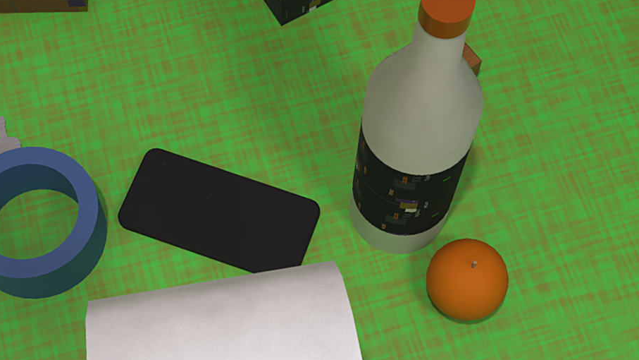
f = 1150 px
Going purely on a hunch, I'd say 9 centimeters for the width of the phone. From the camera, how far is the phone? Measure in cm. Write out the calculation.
Real span ≈ 7.1 cm
Edges: (205, 255), (232, 173)
Apparent span = √((232 - 205)² + (255 - 173)²) = 86 px
Distance from the camera = focal length × real span / apparent span = 1150 × 7.1 / 86 = 94.9 cm
